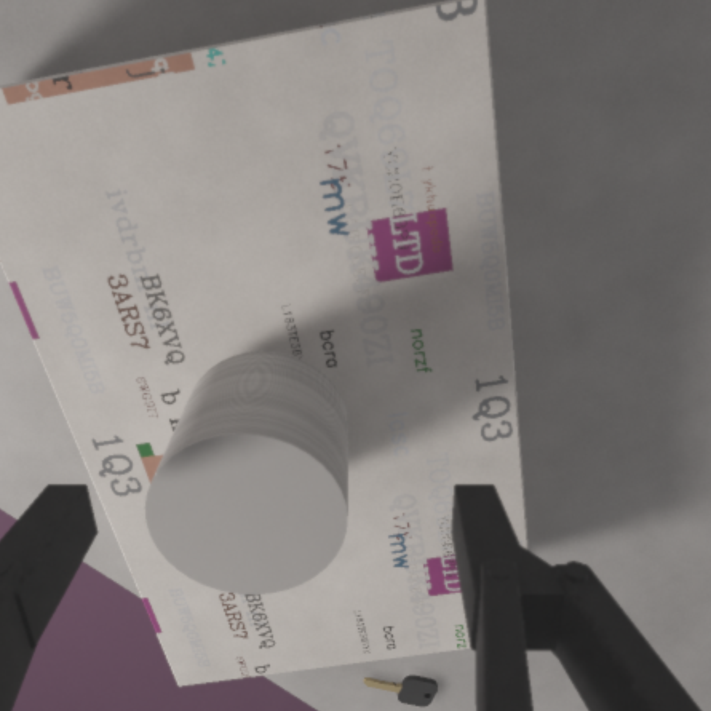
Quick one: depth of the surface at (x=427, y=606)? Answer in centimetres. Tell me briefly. I'd estimate 26.4 centimeters.
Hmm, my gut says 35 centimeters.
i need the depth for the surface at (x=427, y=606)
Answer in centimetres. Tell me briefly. About 26.4 centimeters.
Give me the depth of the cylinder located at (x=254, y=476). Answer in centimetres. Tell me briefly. 17.5 centimeters from the camera.
